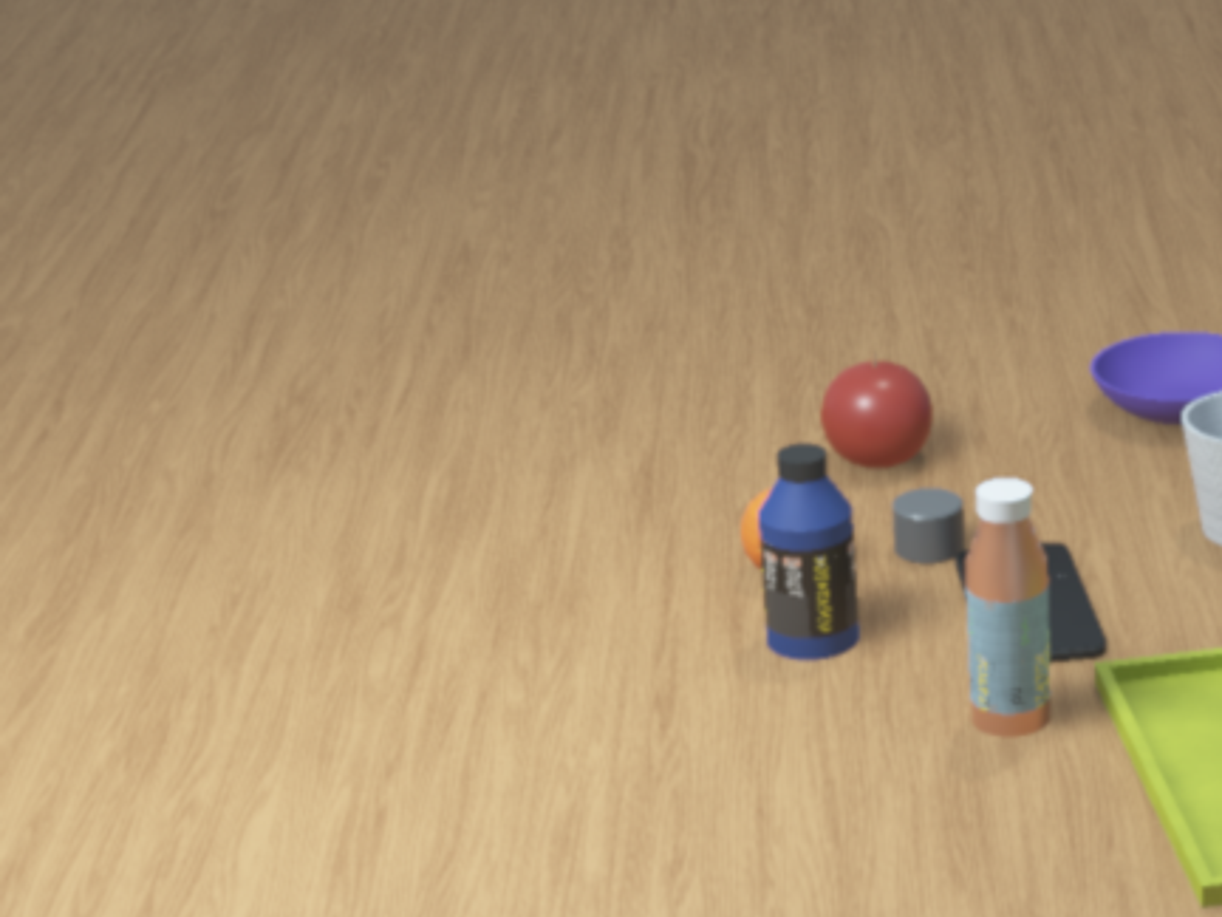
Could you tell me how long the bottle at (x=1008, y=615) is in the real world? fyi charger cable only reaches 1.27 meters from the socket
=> 0.15 meters, roughly.
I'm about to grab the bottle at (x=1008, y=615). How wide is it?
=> I'd say 0.04 meters.
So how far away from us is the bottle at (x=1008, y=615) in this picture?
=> Its depth is about 1.67 meters.
